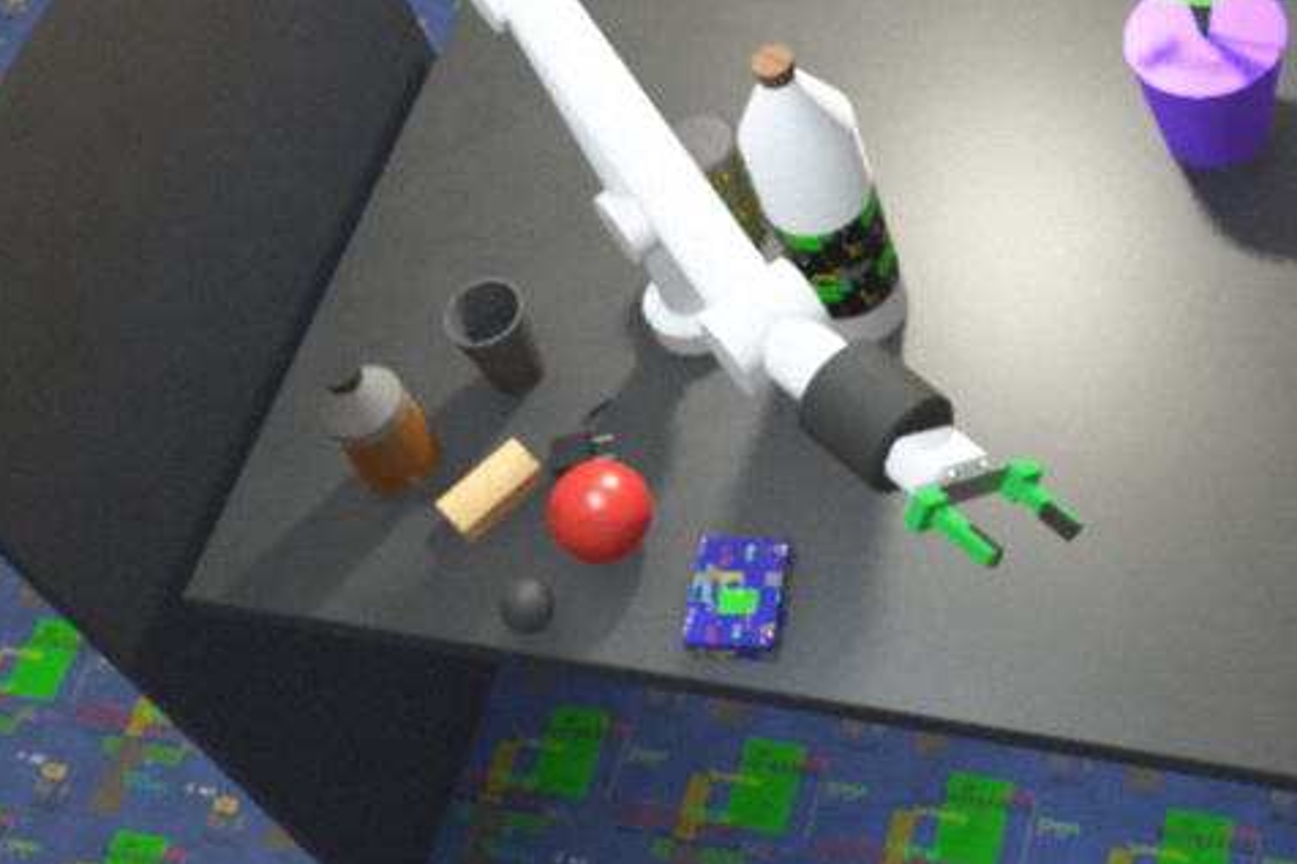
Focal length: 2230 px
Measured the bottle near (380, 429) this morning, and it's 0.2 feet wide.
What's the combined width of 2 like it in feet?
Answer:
0.4 feet
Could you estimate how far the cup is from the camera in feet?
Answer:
~6 feet
